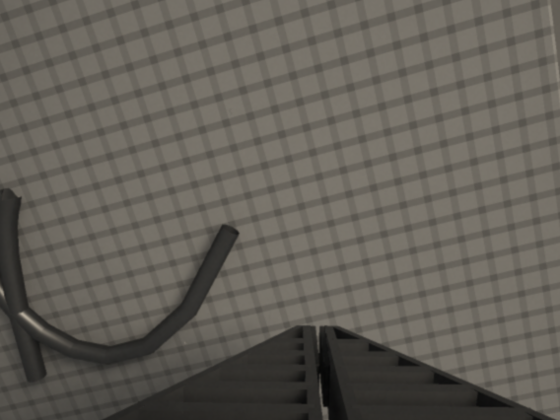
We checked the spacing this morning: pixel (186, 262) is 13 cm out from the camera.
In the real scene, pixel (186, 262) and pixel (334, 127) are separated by 6 cm, point to point.
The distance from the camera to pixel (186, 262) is 13 cm.
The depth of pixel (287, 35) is 11 cm.
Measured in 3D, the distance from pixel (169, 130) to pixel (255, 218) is 4 cm.
